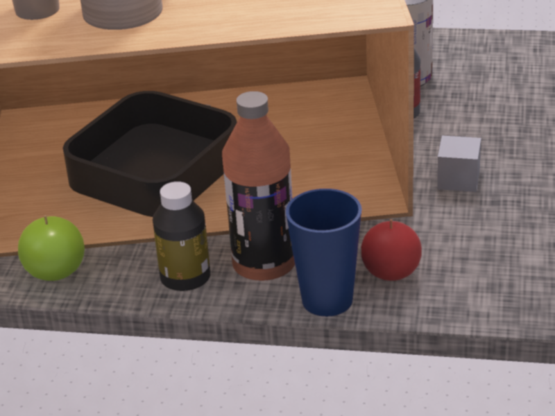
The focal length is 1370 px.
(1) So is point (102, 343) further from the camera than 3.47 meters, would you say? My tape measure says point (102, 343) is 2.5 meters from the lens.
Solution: no
